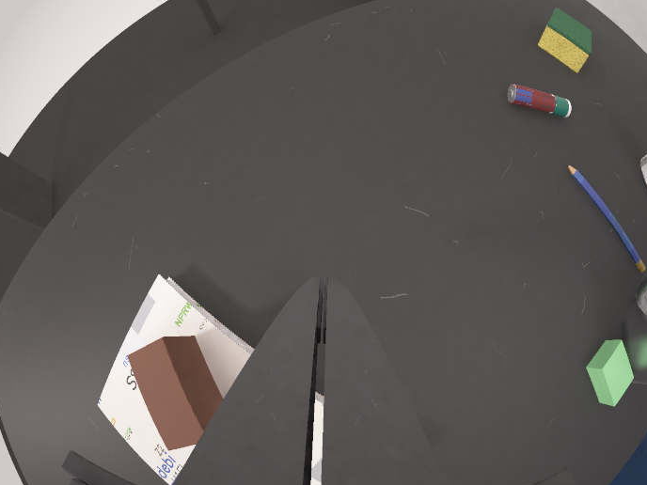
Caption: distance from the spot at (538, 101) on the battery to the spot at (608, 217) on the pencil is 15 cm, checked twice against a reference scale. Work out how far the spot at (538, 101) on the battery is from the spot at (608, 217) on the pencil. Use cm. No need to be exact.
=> 15 cm
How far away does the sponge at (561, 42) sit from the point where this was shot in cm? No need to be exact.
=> 22 cm
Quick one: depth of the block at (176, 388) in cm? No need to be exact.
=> 14 cm
